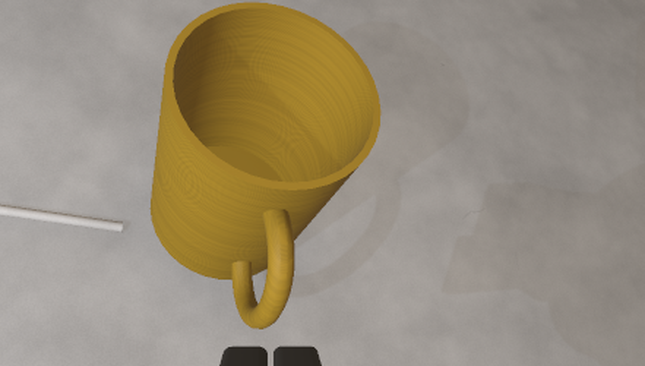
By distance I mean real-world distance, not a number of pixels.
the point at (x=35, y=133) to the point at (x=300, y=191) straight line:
17 centimeters
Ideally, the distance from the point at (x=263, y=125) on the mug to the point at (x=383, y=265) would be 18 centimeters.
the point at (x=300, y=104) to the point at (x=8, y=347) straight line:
18 centimeters
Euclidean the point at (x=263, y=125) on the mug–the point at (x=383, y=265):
11 centimeters
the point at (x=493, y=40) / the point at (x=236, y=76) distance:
27 centimeters
